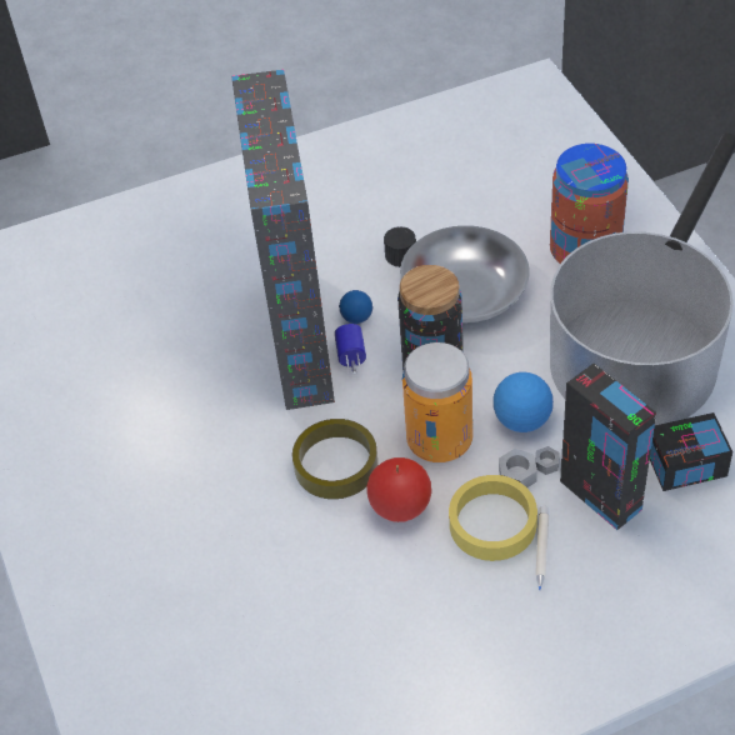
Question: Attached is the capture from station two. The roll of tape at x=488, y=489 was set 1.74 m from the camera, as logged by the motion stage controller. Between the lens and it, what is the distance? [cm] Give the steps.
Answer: Depth = 174.0 cm, as given
No estimate is needed, so the answer is 174.0 cm.
